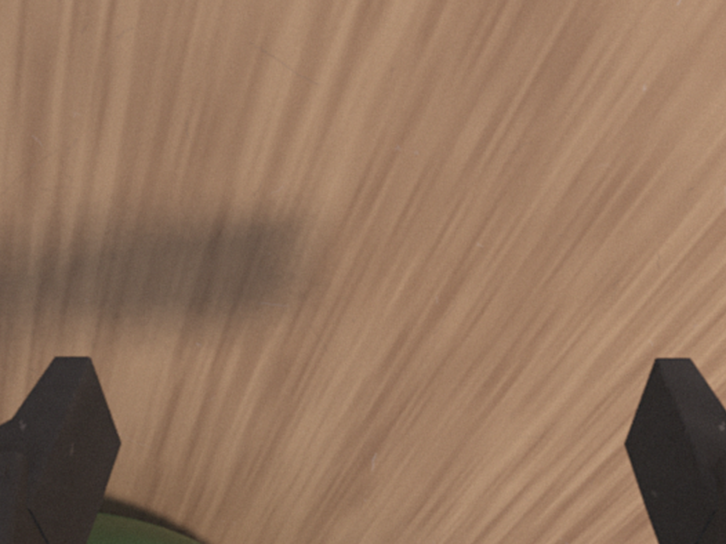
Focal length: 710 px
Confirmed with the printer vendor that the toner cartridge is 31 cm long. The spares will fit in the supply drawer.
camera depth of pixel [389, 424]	21.6 cm
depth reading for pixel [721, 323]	18.6 cm
